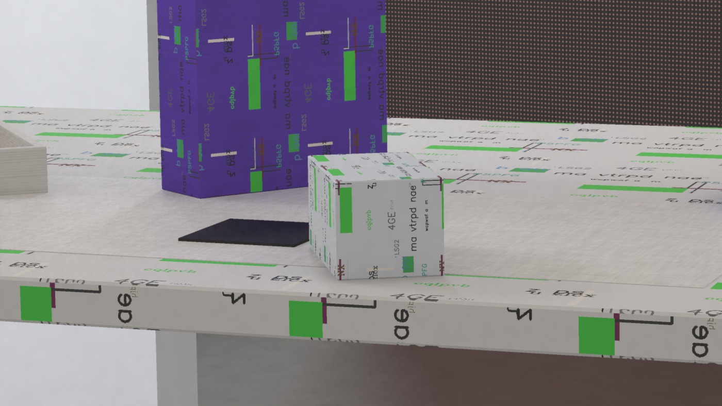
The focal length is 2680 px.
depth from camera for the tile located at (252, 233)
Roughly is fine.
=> 6 ft
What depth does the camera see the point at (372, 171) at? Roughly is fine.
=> 6 ft
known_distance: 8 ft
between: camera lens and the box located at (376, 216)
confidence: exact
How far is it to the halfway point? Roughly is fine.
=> 4 ft
